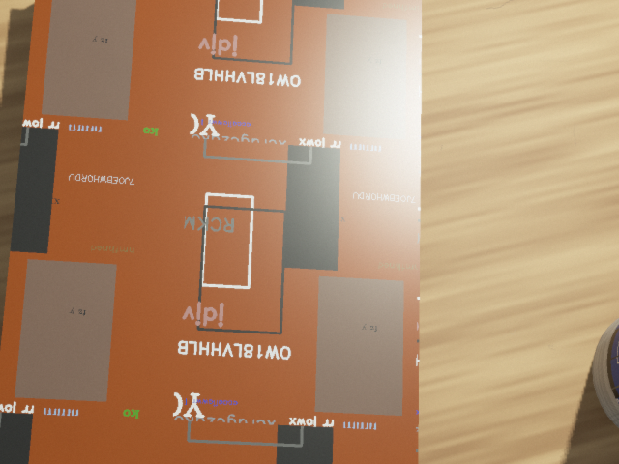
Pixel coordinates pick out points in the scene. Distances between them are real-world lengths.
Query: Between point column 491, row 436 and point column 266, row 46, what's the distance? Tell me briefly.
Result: approx 0.152 metres
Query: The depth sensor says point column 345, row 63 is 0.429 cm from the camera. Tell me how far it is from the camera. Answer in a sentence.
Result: Roughly 0.429 metres. The 0.429 cm figure must have the wrong number or unit.
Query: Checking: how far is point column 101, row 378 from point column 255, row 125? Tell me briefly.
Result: About 0.097 metres.
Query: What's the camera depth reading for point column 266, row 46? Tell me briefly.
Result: Maybe 0.427 metres.
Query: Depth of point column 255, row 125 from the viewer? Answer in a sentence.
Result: I'd say 0.419 metres.
